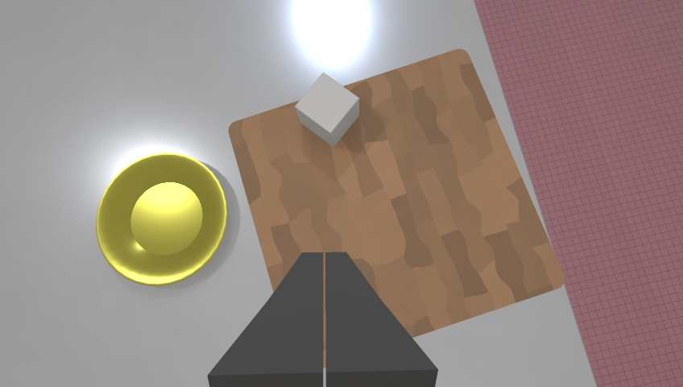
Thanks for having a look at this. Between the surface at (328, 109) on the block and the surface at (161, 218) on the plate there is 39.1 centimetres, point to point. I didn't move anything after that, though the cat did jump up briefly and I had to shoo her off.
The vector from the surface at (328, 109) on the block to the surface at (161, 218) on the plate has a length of 39.1 centimetres.
